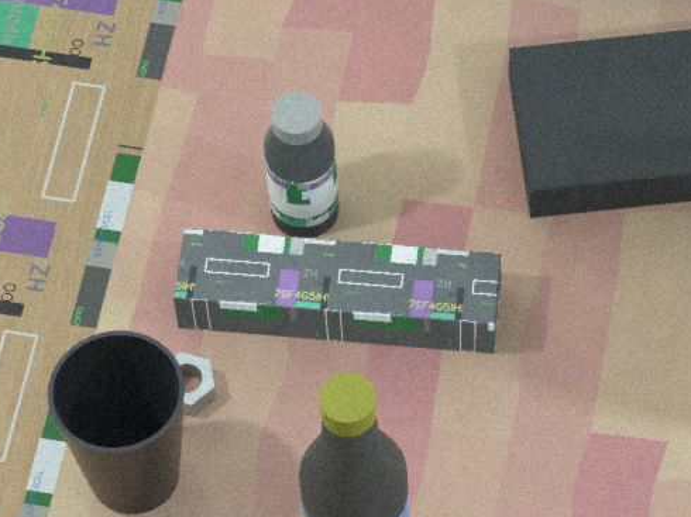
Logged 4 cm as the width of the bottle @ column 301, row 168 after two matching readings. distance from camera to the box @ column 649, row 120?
Depth: 188 cm.
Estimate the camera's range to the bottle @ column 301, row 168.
That's 182 cm.
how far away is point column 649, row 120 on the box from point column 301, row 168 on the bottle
Straight line: 22 cm.
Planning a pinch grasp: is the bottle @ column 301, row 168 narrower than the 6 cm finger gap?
Yes.
